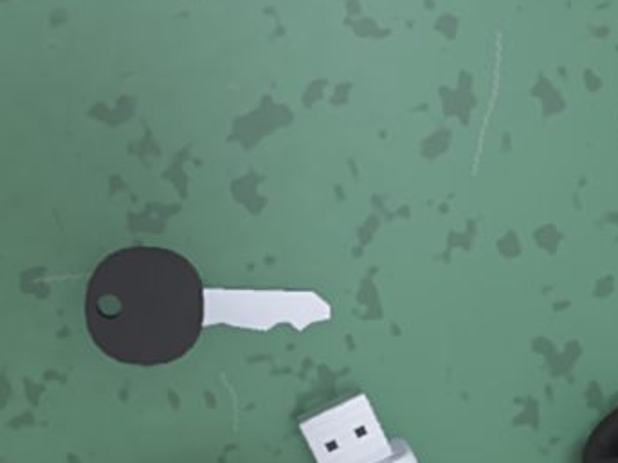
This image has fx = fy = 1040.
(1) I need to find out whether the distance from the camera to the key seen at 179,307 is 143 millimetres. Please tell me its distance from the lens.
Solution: 168 millimetres
